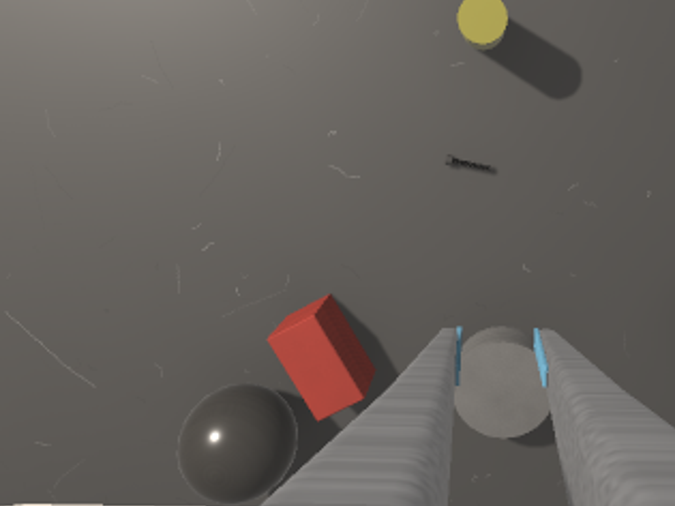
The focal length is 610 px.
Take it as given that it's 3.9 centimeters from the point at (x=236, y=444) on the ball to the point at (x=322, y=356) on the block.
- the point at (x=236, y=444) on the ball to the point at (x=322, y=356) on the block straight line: 3.9 centimeters
